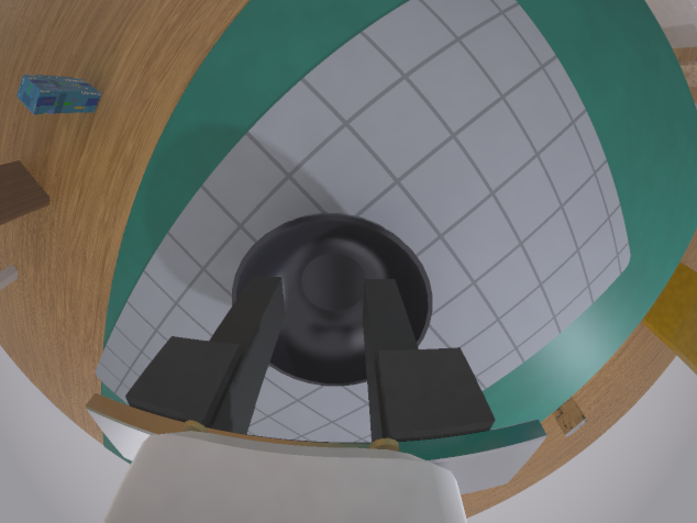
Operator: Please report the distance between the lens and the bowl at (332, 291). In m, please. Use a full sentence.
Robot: The z-distance from the camera to the bowl at (332, 291) is 0.212 m.
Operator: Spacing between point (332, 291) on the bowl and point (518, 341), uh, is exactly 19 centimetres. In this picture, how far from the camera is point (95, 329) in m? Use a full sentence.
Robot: The distance between the lens and point (95, 329) is 1.362 m.
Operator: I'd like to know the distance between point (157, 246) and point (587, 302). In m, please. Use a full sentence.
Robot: The 3D distance between point (157, 246) and point (587, 302) comes to 0.417 m.
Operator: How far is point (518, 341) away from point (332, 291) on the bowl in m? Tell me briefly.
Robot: Straight-line distance, point (332, 291) on the bowl to point (518, 341): 0.19 m.
